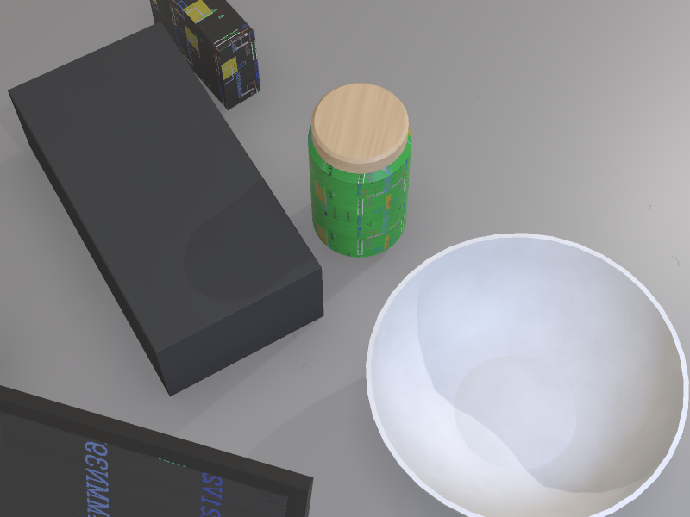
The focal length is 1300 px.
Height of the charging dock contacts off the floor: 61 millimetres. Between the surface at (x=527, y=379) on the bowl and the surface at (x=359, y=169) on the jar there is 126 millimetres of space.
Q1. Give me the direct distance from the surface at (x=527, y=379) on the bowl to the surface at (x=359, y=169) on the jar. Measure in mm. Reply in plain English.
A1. I get 126 millimetres.

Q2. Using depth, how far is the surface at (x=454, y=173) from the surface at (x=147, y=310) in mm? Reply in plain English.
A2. I get 178 millimetres.

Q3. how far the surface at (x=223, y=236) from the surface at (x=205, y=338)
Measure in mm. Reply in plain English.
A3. I get 46 millimetres.

